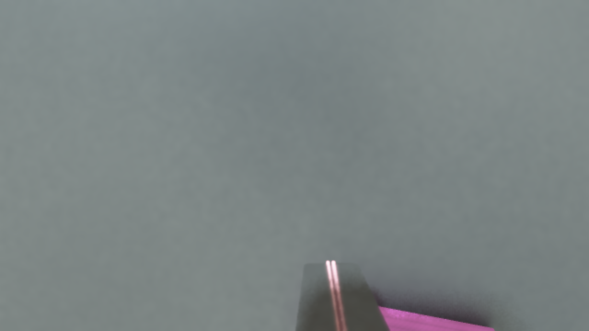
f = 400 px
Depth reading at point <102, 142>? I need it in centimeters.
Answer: Maybe 11.4 centimeters.
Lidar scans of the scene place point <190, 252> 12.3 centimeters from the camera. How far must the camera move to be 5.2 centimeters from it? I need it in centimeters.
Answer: Going by the figure you gave, it's 7.1 centimeters.
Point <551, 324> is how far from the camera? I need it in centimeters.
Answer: It's 14.1 centimeters away.
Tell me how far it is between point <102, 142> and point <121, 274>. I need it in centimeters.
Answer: I get 4.4 centimeters.
